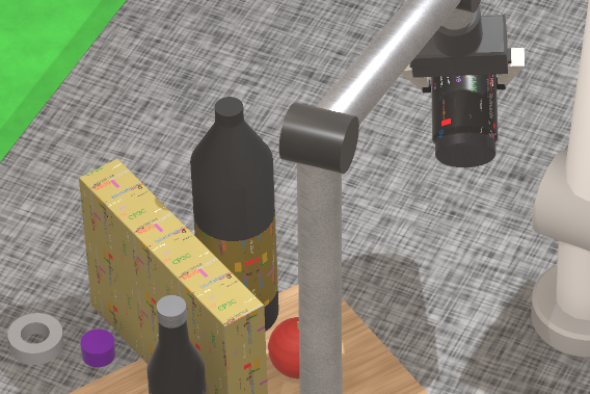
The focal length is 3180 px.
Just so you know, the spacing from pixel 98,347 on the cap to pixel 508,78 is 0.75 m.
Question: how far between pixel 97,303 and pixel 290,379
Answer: I get 0.33 m.

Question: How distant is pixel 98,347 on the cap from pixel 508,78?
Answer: Straight line: 0.75 m.

